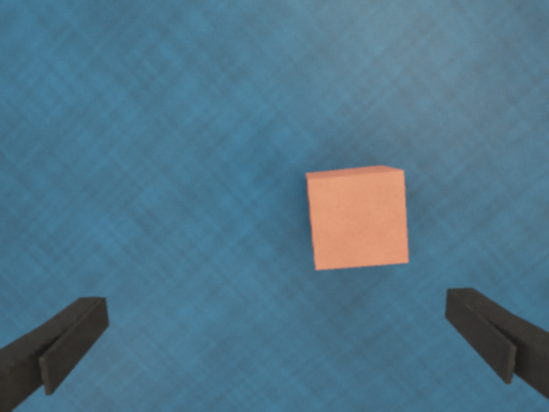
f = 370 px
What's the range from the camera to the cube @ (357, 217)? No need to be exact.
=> Approx. 14 cm.
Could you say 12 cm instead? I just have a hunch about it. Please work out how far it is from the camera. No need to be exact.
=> Approx. 14 cm.
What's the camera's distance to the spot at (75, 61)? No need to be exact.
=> Approx. 17 cm.
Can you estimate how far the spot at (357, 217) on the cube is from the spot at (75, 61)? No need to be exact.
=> Approx. 15 cm.
